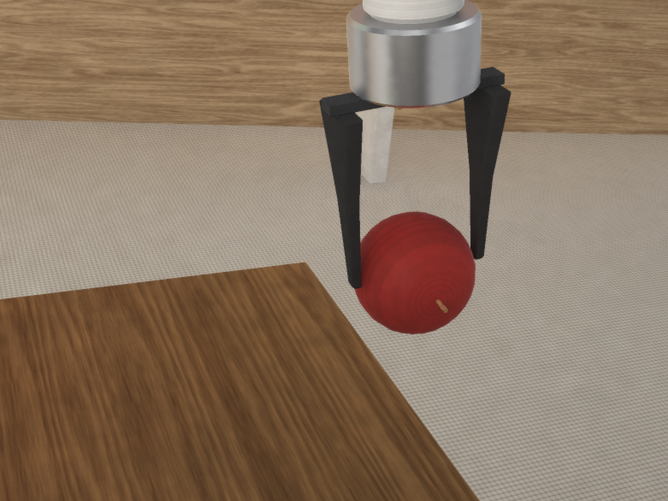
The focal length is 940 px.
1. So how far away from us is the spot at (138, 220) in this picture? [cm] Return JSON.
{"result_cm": 280}
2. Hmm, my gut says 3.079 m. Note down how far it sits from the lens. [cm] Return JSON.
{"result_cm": 280}
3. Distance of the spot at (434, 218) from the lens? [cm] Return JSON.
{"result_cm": 51.3}
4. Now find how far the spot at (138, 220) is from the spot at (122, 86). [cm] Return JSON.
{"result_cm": 81.2}
